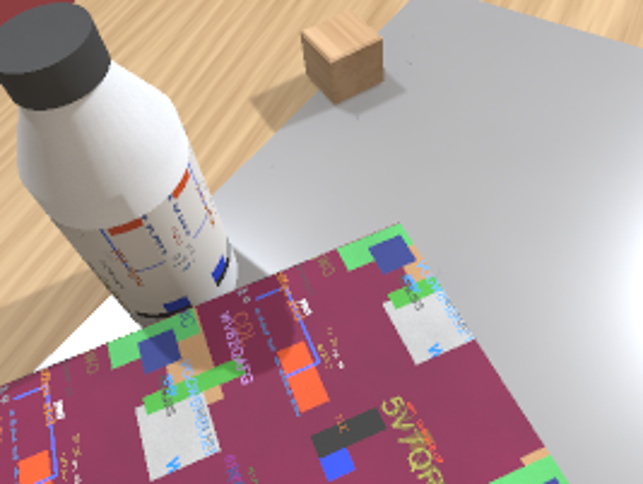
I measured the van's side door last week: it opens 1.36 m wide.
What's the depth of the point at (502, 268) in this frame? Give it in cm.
24.5

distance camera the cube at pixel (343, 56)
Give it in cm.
28.1

